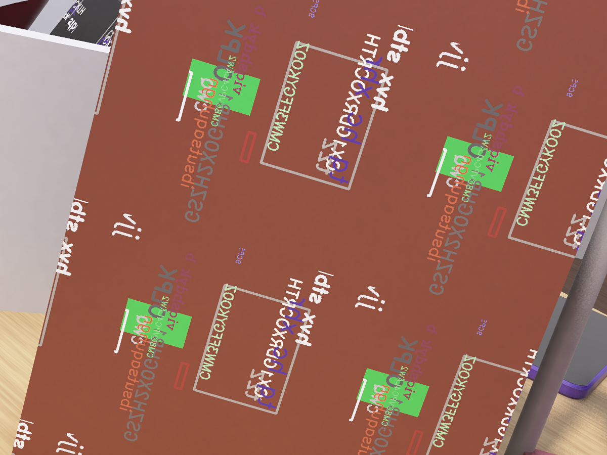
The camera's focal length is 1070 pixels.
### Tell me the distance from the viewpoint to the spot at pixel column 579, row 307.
42.5cm

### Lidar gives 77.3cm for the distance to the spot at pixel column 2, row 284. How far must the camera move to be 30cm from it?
47.3cm

